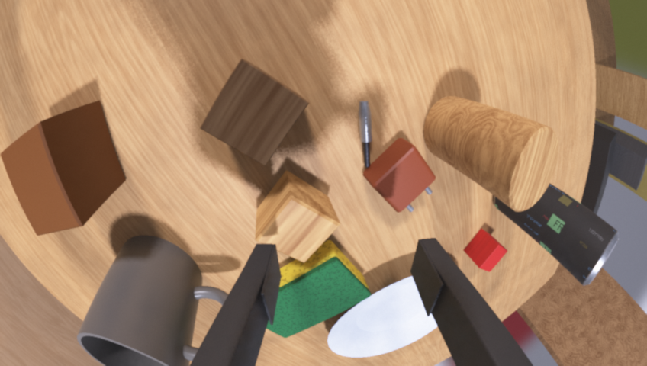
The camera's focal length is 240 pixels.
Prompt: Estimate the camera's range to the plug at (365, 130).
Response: 143 mm

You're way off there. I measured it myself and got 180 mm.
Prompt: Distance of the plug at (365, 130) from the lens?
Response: 180 mm

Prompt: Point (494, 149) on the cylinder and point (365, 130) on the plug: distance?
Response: 94 mm

